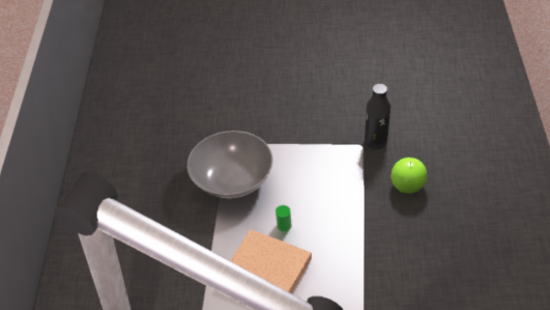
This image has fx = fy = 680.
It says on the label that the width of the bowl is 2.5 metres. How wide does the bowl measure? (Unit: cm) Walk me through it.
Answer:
2.5 metres can't be right, so I'll go by the picture.
Depth ≈ 148.9 cm
Endpoints: (187, 164), (271, 164)
Apparent span = 271 - 187 = 84 px
Physical span = depth * apparent span / focal length = 148.9 * 84 / 680 = 18.4 cm
